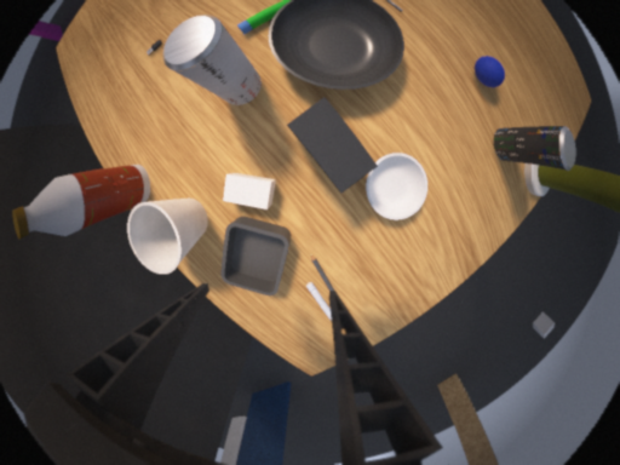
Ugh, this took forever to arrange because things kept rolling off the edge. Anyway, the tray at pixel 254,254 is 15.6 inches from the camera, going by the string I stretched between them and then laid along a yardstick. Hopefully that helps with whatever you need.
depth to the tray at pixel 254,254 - 15.6 inches
